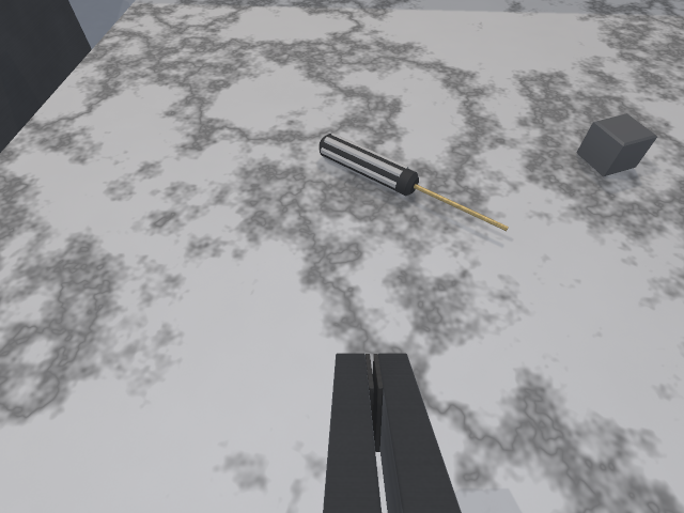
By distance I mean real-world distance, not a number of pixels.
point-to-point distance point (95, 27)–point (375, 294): 95.2 inches.
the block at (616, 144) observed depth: 11.3 inches.
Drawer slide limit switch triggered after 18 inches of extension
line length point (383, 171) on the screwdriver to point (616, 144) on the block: 6.4 inches.
